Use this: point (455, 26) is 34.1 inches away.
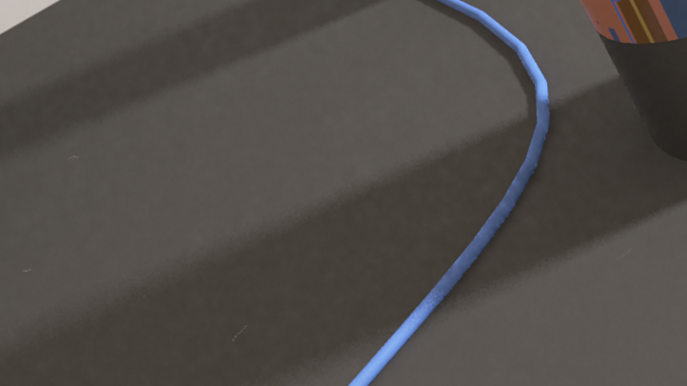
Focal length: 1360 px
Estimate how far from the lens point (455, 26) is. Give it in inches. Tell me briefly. Depth: 34.1 inches.
